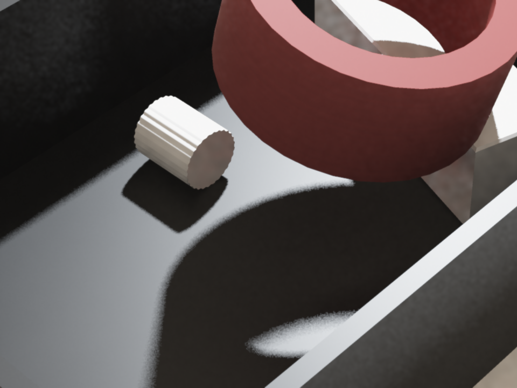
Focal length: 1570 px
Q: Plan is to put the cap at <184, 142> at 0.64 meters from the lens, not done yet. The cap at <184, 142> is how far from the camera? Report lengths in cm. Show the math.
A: Physical size ≈ 3.7 cm
Edge pixels: (143, 114), (225, 169)
Size in the image = √((225 − 143)² + (169 − 114)²) = 99 px
Depth = focal length × physical size ÷ size in the image = 1570 × 3.7 ÷ 99 = 58.7 cm
